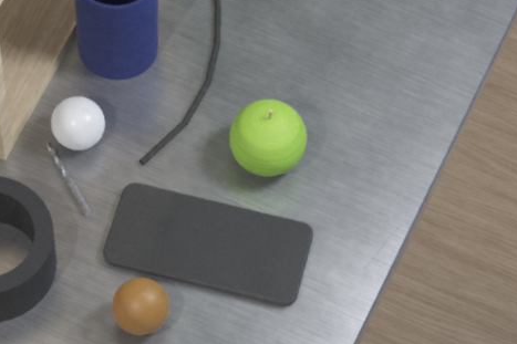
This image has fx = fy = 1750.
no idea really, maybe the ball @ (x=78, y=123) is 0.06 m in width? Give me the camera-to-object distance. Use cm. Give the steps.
Physical size ~ 4.1 cm
Endpoints: (55, 111), (101, 135)
Size in pixels = sqrt((101 - 55)**2 + (135 - 111)**2) = 52 px
Distance from the camera = focal length * physical size / size in pixels = 1750 * 4.1 / 52 = 138.0 cm
